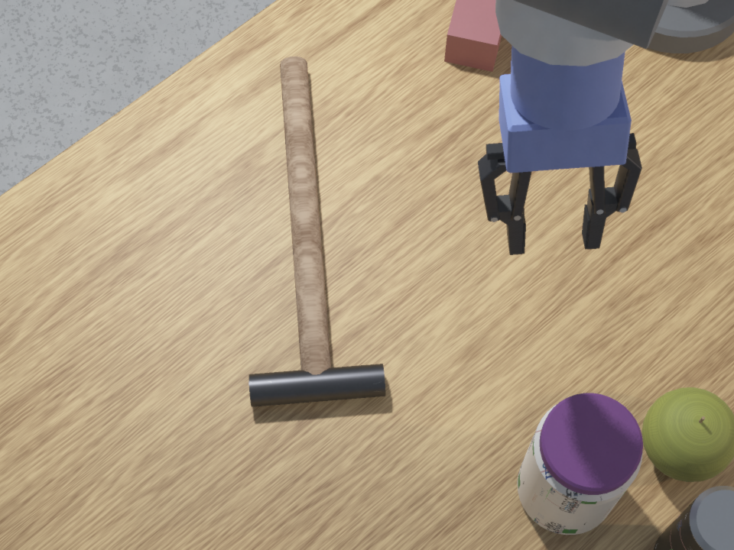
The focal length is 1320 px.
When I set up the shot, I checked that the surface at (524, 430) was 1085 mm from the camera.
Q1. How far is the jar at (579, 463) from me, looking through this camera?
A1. 935 mm.

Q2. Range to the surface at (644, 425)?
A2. 1048 mm from the camera.

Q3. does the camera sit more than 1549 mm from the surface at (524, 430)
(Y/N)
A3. N

